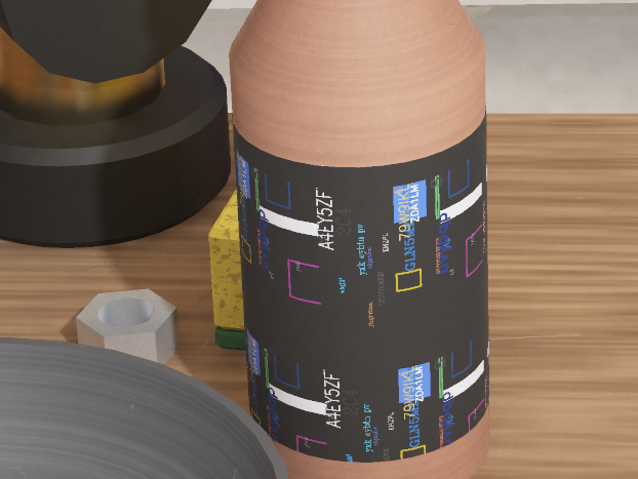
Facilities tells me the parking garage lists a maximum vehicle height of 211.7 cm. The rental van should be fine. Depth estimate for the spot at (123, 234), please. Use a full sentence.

Along the camera's viewing axis, the spot at (123, 234) is 89 cm out.

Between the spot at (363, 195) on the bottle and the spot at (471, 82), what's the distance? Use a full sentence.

Measured in 3D, the distance from the spot at (363, 195) on the bottle to the spot at (471, 82) is 3.9 cm.

